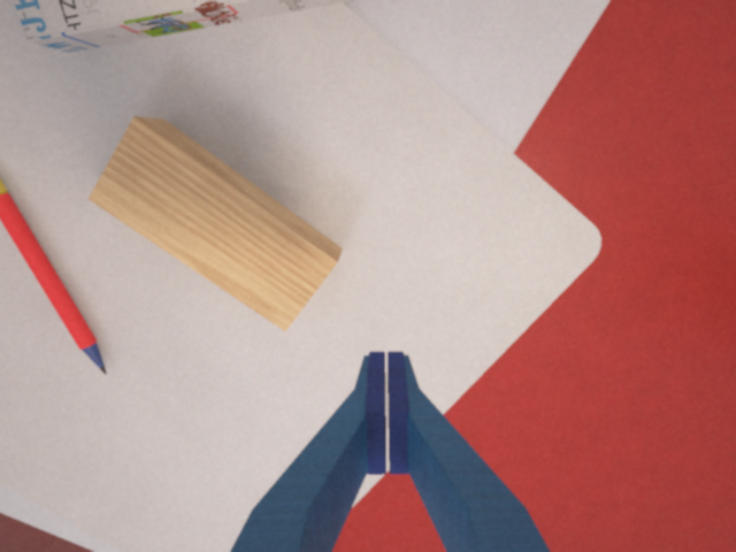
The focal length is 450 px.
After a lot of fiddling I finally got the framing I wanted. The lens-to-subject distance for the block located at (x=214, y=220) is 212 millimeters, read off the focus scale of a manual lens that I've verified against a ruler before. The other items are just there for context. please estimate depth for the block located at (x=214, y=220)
212 millimeters
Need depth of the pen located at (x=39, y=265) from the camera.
243 millimeters
